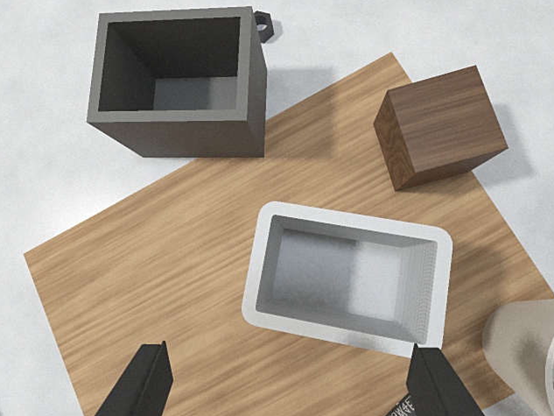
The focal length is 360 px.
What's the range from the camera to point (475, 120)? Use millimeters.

Roughly 202 millimeters.

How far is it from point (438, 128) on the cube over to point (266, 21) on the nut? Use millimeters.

159 millimeters

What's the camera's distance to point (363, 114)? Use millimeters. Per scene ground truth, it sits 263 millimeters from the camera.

The camera is 263 millimeters from point (363, 114).

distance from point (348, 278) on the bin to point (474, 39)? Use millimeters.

Straight line: 199 millimeters.

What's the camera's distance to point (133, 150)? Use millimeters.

Depth: 257 millimeters.

